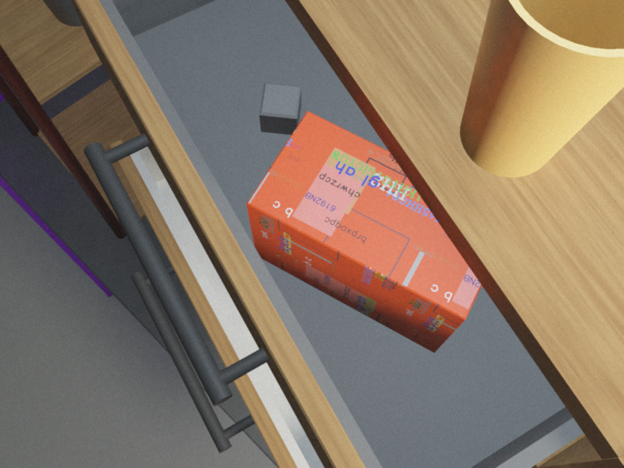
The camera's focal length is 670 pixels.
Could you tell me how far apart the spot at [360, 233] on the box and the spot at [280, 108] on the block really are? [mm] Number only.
127
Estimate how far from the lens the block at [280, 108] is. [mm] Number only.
423
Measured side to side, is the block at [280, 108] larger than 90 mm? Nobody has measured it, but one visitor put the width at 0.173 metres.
No.
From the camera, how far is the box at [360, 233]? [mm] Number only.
333
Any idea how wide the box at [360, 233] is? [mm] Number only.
120
